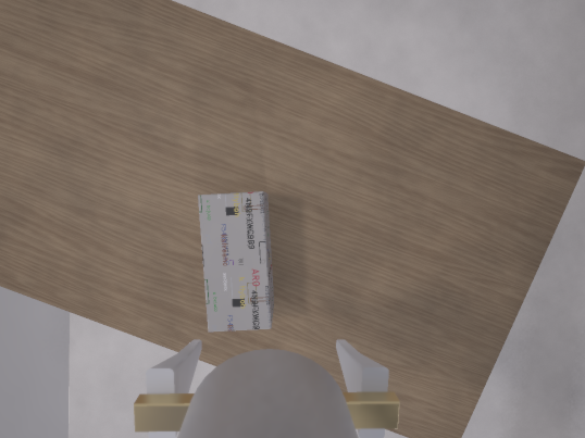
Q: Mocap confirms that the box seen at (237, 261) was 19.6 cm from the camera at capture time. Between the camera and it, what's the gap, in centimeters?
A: Based on your figure, 19.6 cm.
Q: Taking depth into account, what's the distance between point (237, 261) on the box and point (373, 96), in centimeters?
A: It comes to 17.2 cm.
